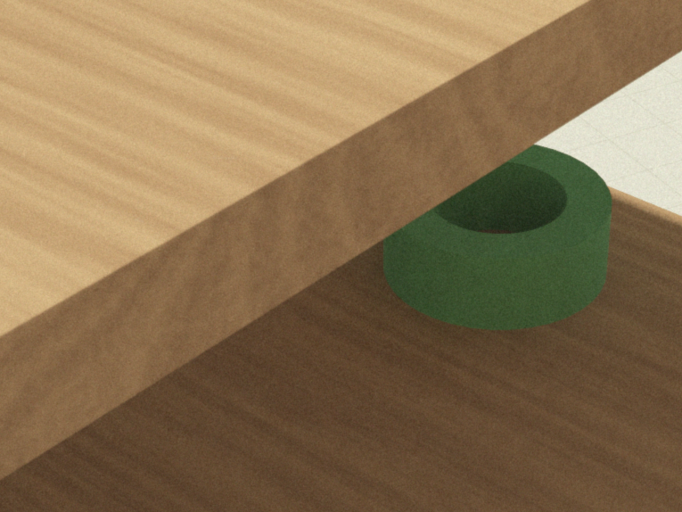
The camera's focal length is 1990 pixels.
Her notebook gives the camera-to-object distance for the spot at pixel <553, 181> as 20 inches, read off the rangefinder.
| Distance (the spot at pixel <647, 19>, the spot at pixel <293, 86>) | 3 inches. |
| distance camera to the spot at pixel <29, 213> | 10 inches. |
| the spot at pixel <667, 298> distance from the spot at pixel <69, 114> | 10 inches. |
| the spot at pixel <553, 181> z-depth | 20 inches. |
